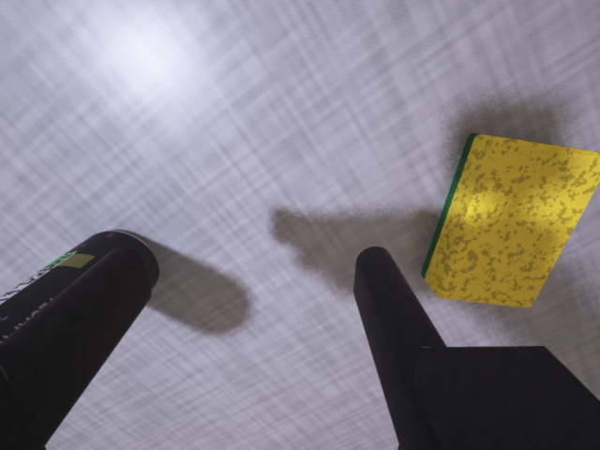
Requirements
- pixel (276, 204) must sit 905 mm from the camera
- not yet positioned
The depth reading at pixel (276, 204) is 193 mm.
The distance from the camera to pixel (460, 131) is 176 mm.
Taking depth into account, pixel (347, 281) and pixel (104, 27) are 208 mm apart.
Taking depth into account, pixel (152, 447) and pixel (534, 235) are 372 mm apart.
